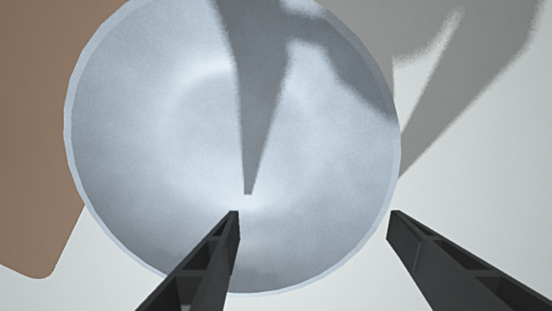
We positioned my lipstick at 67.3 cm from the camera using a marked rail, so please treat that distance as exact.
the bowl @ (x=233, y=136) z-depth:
10.9 cm.
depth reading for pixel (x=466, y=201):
12.2 cm.
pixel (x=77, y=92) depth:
8.3 cm.
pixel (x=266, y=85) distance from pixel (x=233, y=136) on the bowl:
3 cm.
